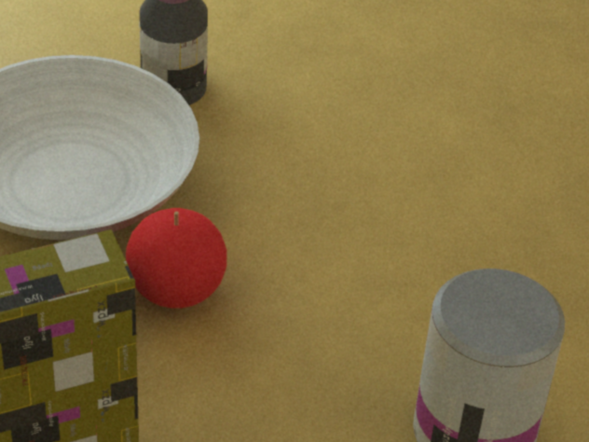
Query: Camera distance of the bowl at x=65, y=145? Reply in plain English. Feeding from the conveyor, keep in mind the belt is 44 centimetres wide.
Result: The bowl at x=65, y=145 sits about 113.8 centimetres away.
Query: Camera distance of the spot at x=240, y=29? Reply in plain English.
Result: Roughly 125.2 centimetres from the viewpoint.
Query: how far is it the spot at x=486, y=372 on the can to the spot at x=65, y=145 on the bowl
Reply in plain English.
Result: They're about 39.7 centimetres apart.
